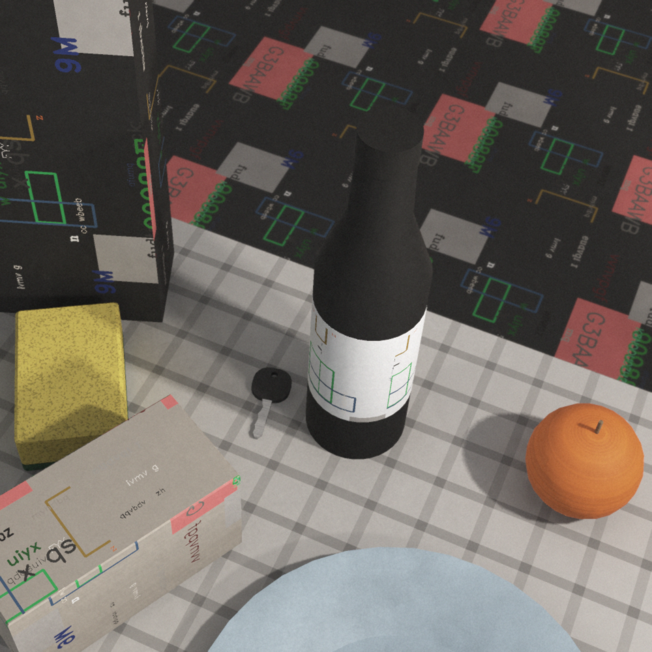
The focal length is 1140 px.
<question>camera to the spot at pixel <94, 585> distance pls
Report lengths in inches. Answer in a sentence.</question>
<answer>In camera coordinates, the spot at pixel <94, 585> has a depth of 21.6 inches.</answer>
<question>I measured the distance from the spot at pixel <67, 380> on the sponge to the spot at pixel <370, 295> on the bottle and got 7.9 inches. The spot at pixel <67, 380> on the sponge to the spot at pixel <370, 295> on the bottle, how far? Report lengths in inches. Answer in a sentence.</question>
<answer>A straight line from the spot at pixel <67, 380> on the sponge to the spot at pixel <370, 295> on the bottle would be 7.9 inches long.</answer>
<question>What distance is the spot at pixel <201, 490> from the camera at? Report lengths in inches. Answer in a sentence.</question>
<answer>Seen from the camera, the spot at pixel <201, 490> lies at a depth of 22.2 inches.</answer>
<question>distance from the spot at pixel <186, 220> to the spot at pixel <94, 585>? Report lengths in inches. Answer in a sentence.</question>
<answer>Measured in 3D, the distance from the spot at pixel <186, 220> to the spot at pixel <94, 585> is 42.6 inches.</answer>
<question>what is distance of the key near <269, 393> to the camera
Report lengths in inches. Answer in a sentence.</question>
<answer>The camera sees the key near <269, 393> at a depth of 27 inches.</answer>
